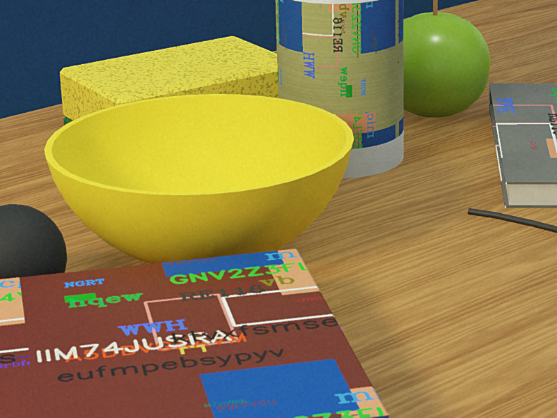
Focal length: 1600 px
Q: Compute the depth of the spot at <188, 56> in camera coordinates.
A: 87cm
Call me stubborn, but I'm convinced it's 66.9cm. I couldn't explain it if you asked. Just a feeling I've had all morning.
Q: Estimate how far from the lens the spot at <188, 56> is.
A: 87cm
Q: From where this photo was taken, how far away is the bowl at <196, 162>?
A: 74.8cm
